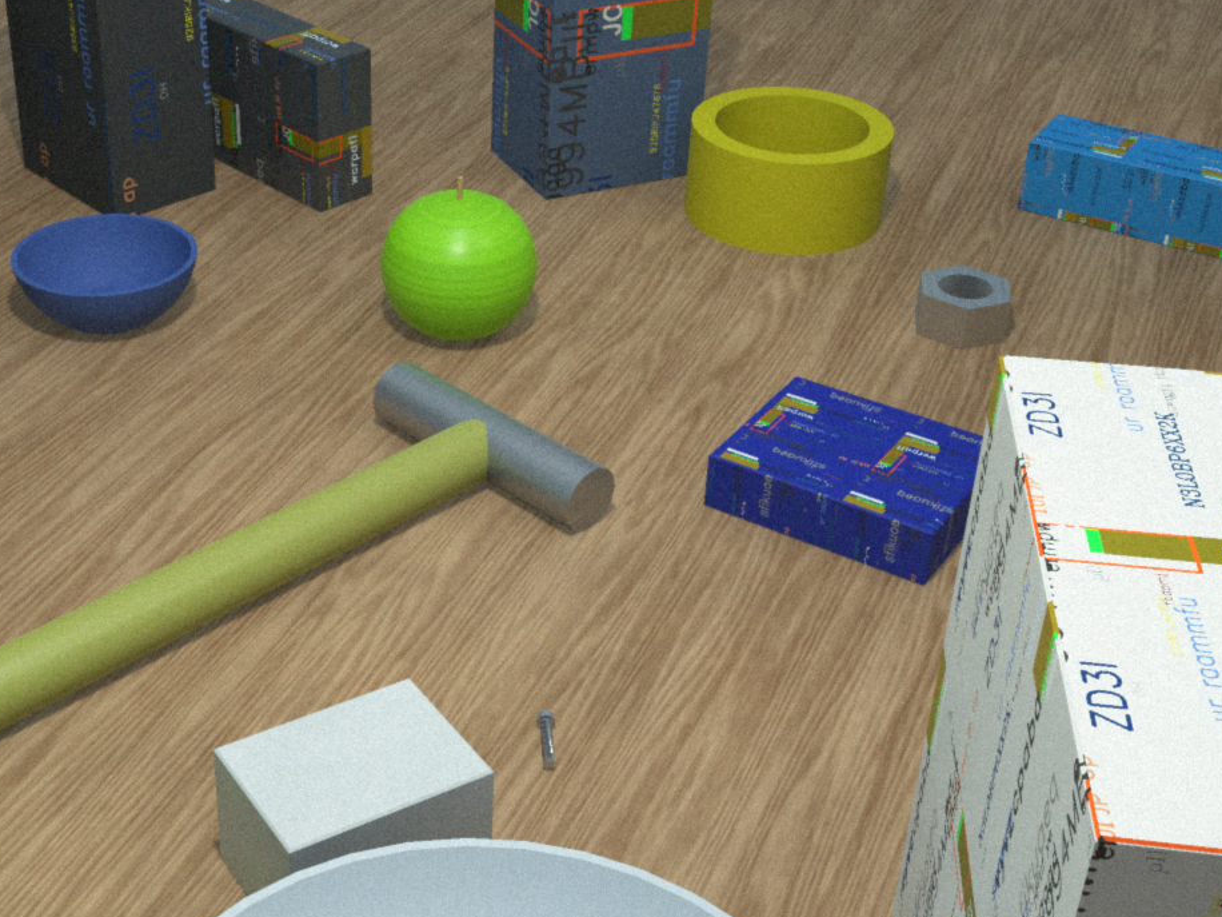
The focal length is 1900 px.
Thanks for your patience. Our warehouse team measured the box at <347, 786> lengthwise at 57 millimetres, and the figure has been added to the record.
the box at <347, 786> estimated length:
57 millimetres
